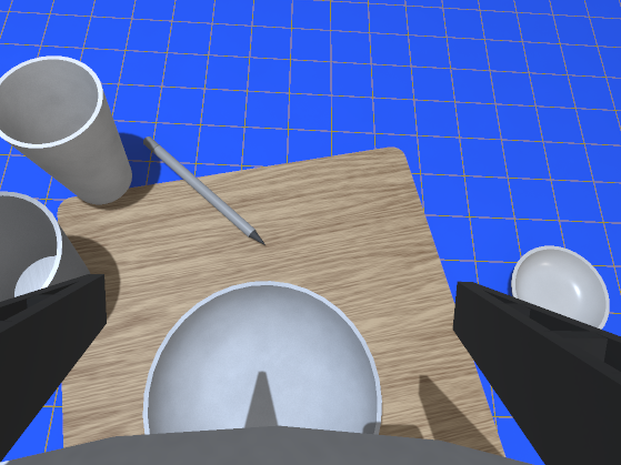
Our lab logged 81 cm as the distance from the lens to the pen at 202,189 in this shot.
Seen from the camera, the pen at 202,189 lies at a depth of 81 cm.
